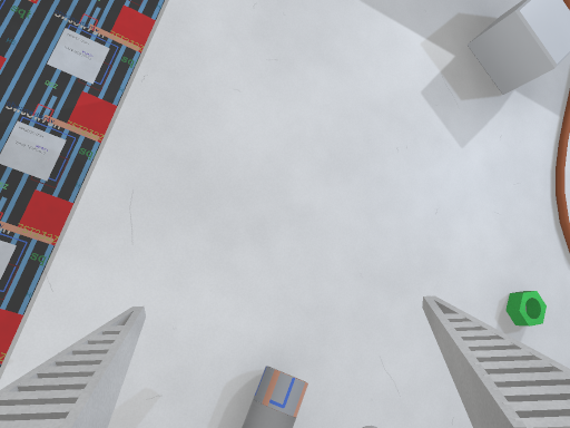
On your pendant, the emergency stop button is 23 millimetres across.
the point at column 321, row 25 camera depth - 266 millimetres.
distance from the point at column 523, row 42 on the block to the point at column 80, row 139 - 874 millimetres.
